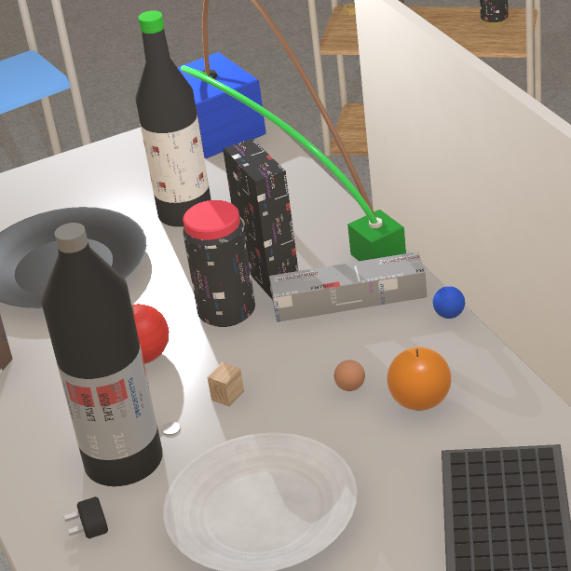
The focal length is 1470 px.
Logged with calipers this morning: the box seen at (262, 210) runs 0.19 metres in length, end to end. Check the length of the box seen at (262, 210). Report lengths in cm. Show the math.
Real size = 19.0 cm (your figure)
Answer: 19.0 cm
